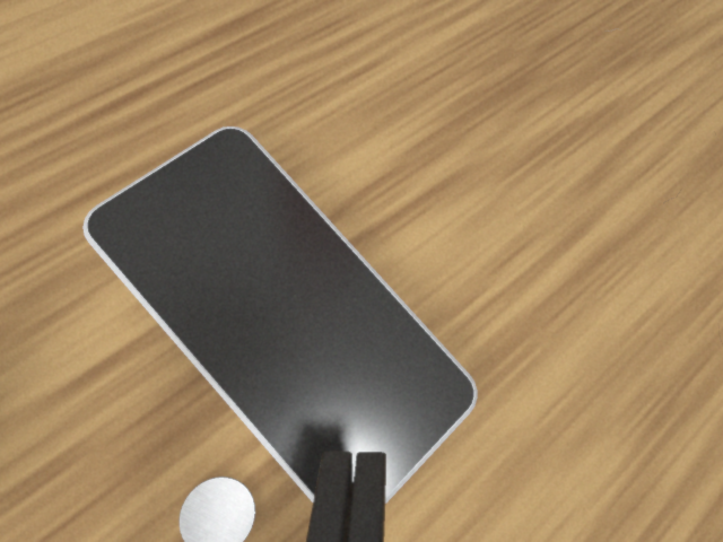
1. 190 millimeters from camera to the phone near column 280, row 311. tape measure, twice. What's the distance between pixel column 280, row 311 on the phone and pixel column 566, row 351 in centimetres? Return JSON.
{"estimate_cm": 12.3}
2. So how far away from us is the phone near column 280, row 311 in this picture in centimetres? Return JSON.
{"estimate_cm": 19}
